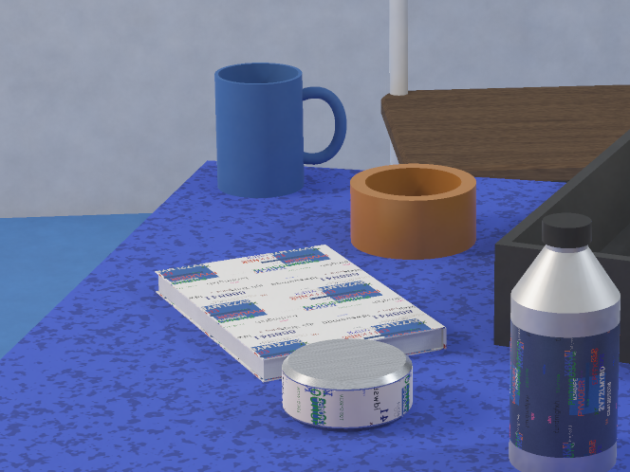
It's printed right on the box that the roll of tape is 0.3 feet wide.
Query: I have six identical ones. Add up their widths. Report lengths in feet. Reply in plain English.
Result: That would be 1.8 feet.
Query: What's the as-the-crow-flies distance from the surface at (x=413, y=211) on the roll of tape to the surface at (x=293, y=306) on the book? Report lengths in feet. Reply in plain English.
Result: As the crow flies, the surface at (x=413, y=211) on the roll of tape to the surface at (x=293, y=306) on the book is 0.5 feet.
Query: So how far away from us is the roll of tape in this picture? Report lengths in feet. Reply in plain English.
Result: The roll of tape is at a depth of 5.8 feet.
